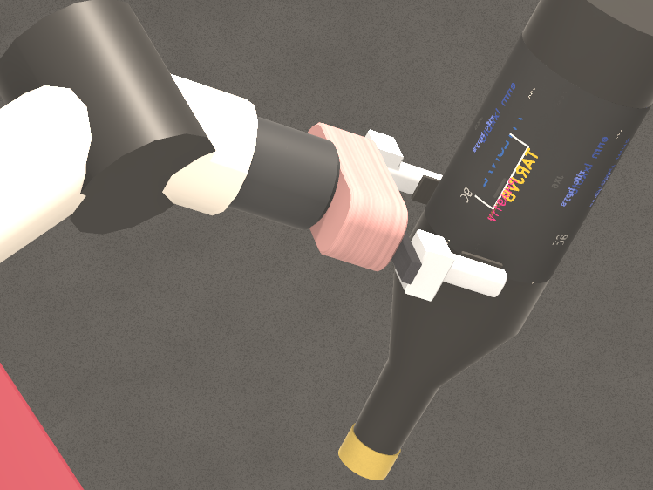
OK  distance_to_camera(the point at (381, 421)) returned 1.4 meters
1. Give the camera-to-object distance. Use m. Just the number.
1.4
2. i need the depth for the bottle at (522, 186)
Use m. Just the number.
1.32
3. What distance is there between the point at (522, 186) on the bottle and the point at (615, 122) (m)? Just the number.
0.06
